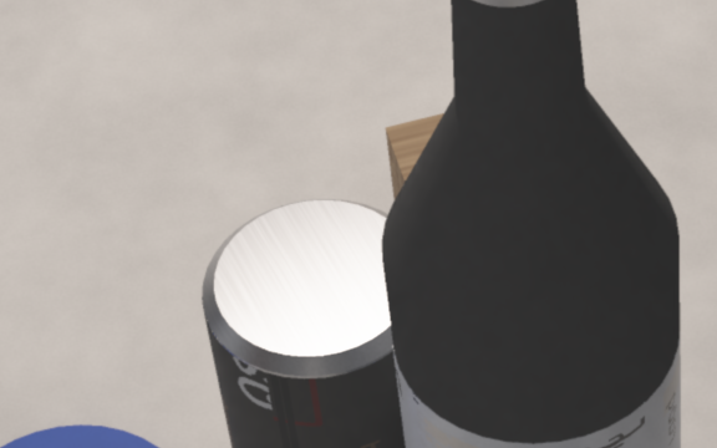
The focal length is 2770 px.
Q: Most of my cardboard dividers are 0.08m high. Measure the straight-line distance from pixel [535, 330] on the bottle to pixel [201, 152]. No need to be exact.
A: 0.33m
